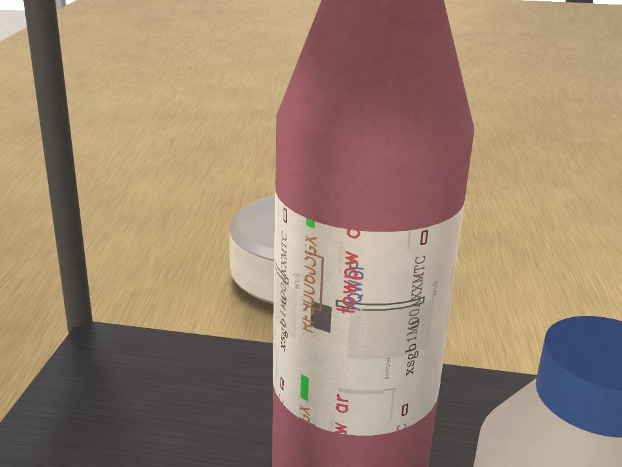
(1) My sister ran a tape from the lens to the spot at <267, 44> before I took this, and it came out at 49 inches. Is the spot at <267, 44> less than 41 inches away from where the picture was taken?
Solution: no
